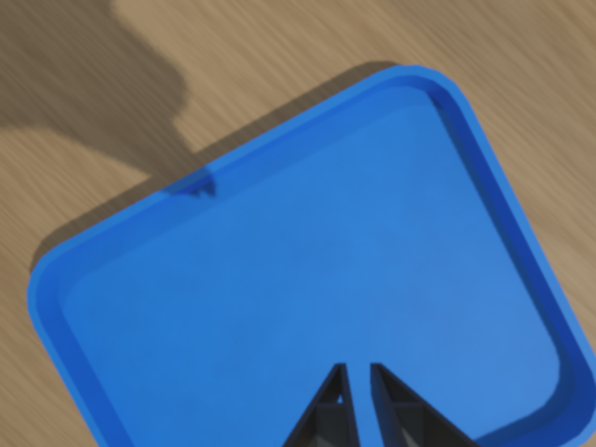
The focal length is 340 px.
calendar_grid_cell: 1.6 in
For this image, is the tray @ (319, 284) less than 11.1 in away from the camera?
yes
